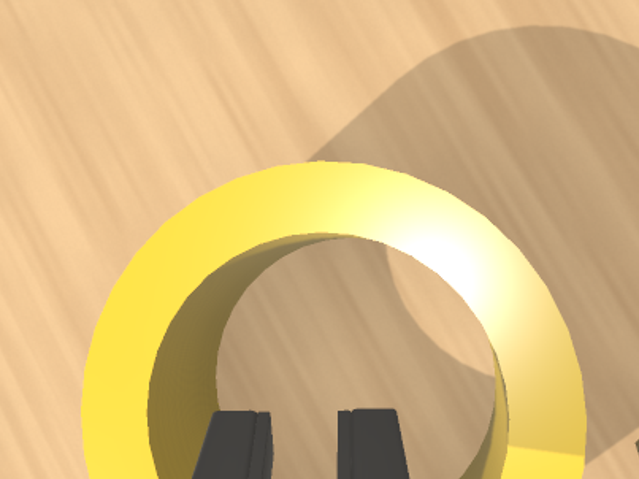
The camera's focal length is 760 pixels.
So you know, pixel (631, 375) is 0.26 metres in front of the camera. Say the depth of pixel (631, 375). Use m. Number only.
0.26

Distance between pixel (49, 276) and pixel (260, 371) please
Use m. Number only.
0.091

